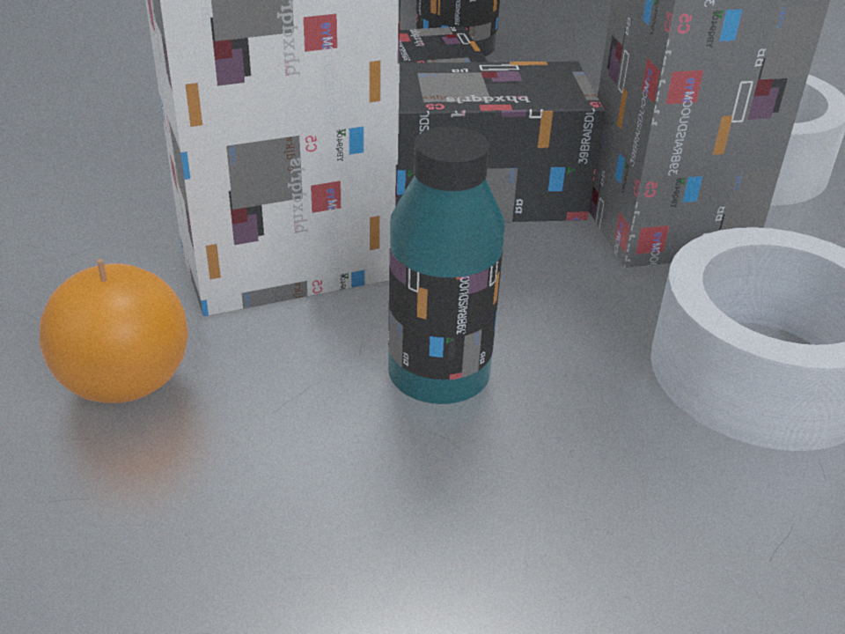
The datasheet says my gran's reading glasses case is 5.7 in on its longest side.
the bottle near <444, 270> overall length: 4.9 in.
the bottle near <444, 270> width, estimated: 1.9 in.
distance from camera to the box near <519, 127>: 20.8 in.
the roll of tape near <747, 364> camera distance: 16 in.
